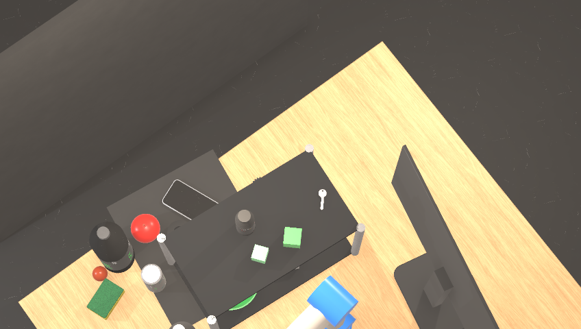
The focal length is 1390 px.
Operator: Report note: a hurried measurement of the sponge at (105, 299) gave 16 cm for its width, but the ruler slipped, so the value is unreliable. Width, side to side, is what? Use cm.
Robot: 6 centimeters
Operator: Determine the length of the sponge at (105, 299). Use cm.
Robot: 9 centimeters
